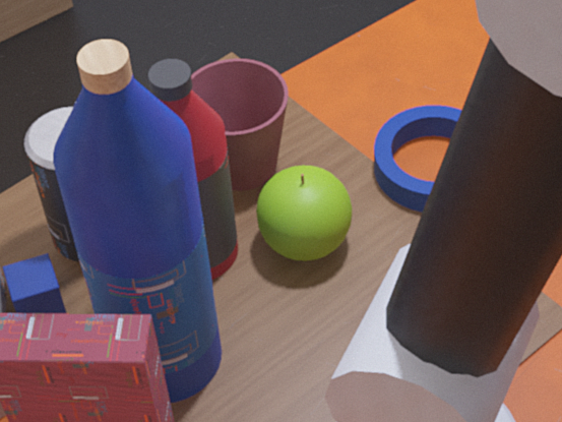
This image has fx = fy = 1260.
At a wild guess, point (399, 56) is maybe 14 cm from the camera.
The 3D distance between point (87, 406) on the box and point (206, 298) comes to 13.6 cm.
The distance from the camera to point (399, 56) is 119.3 cm.
